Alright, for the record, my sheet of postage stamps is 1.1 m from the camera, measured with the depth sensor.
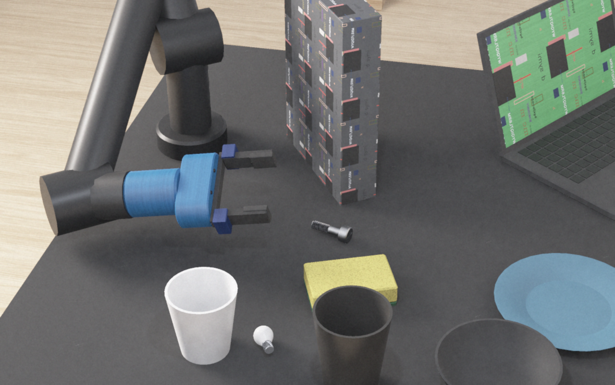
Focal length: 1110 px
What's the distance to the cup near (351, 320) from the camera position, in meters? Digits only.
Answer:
1.27
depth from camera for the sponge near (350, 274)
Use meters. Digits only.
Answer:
1.4
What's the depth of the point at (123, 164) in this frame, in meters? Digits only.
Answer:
1.66
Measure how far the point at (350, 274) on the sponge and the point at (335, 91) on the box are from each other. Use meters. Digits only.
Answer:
0.25
